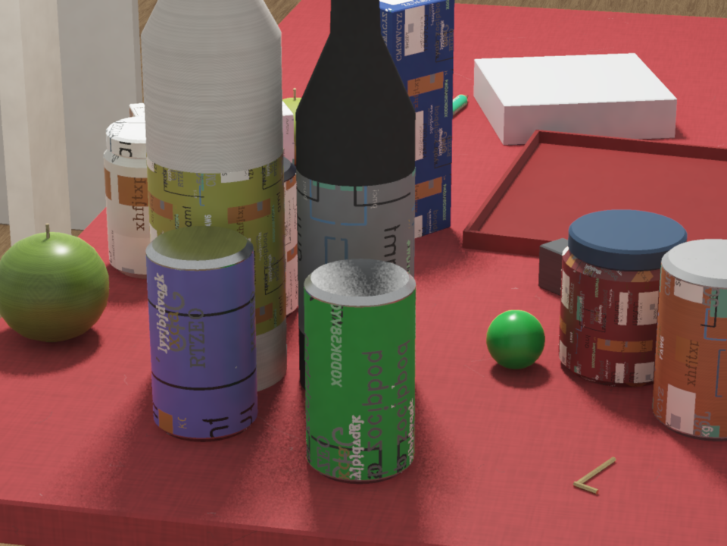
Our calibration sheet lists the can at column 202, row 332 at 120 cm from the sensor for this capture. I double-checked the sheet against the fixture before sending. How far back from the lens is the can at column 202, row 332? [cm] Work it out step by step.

Distance ≈ 120.0 cm (from the question)
There's nothing to calculate: the depth is 120.0 cm.
